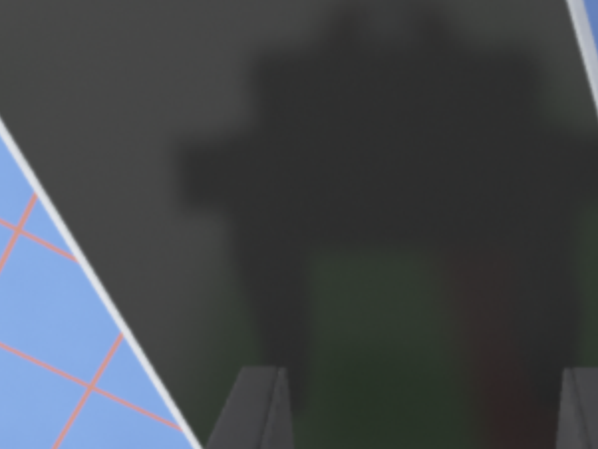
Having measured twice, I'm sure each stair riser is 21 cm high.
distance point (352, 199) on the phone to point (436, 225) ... 1.2 cm
